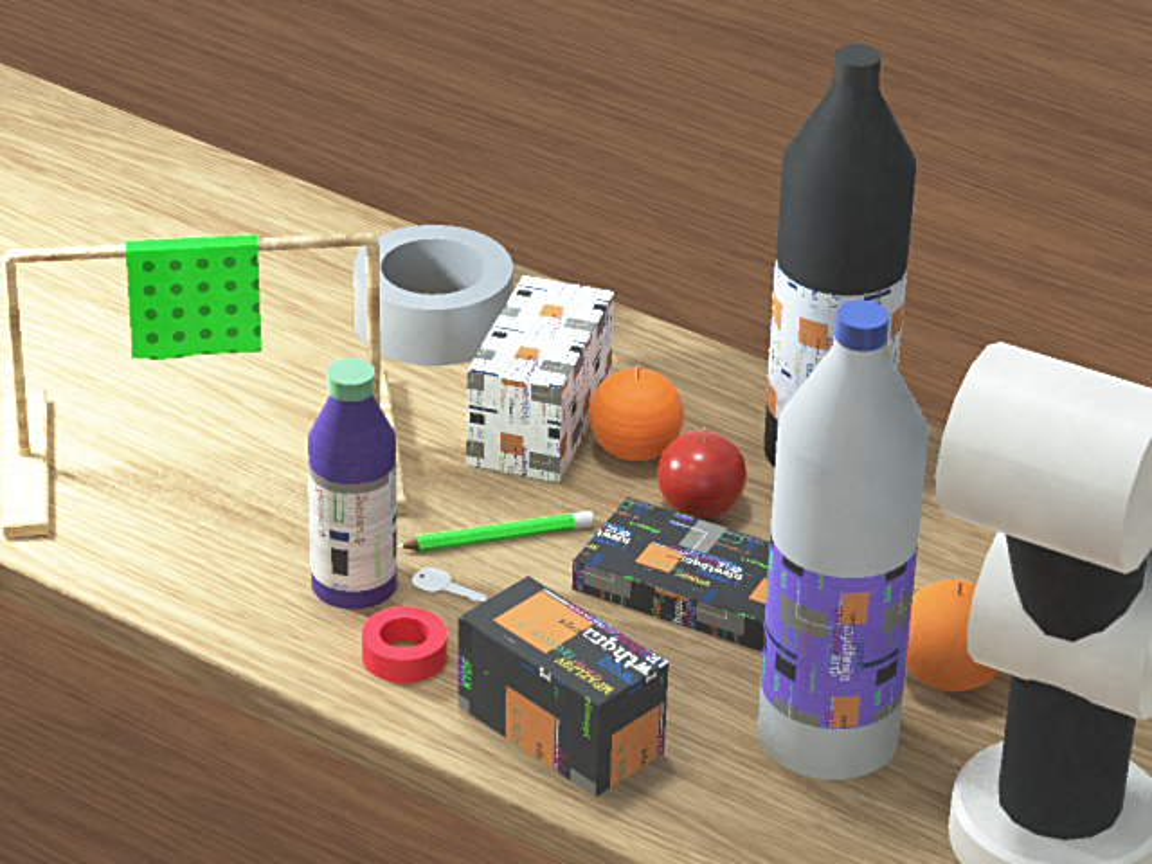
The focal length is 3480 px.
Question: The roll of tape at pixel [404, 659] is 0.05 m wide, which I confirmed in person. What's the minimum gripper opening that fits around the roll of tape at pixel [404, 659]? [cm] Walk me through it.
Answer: True size = 5.0 cm (given)
There's nothing to calculate: the width is 5.0 cm.
